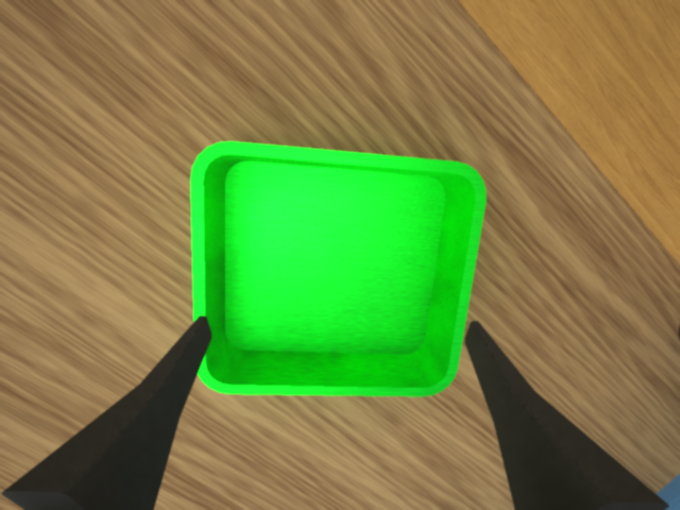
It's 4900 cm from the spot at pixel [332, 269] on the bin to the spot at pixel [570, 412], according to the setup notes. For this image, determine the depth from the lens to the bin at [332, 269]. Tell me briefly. Approximately 27.4 cm.
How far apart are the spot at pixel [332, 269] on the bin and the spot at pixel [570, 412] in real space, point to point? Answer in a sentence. About 30.5 cm, going by the photo. Is 4900 cm a typo?
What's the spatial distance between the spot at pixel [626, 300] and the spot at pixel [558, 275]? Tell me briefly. Roughly 8.1 cm in a straight line.
